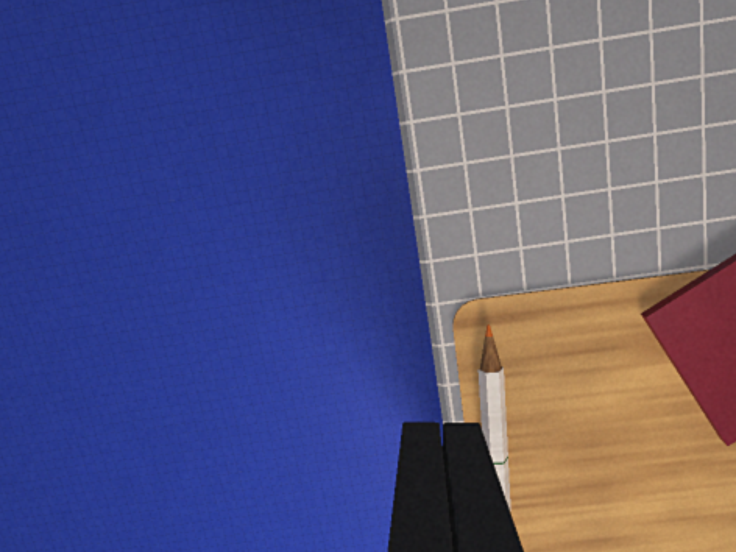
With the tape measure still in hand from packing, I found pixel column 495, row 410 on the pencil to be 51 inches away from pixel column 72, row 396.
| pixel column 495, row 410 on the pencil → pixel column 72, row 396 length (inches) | 51 |
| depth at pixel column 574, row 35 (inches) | 7.1 |
